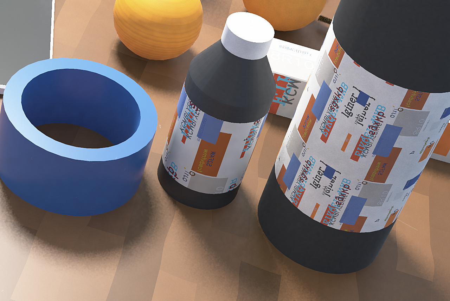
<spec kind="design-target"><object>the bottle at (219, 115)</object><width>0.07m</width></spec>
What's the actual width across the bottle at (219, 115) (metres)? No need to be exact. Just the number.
0.06
